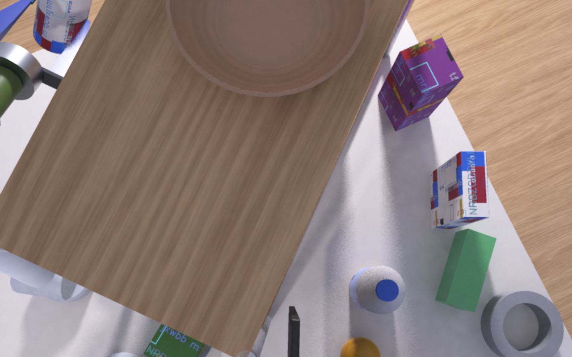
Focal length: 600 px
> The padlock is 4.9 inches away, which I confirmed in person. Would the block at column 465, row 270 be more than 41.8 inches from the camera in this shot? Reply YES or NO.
NO
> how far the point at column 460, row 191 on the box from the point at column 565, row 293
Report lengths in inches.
50.7 inches
